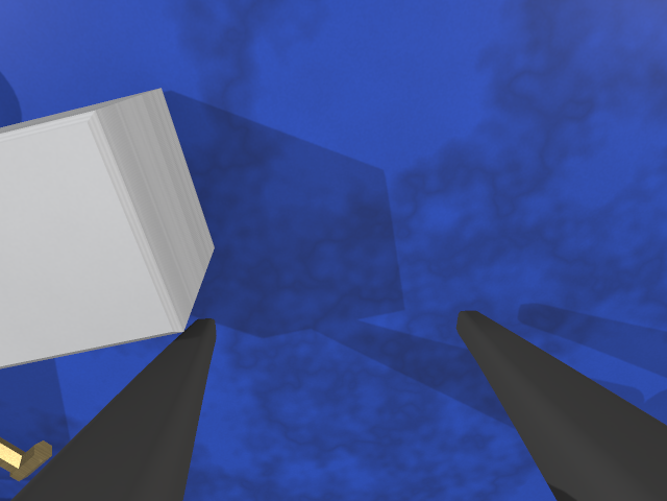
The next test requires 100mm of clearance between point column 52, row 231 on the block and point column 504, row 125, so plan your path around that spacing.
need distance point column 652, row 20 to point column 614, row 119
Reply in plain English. Around 24mm.
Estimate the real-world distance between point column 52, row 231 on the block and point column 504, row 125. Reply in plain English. I get 114mm.
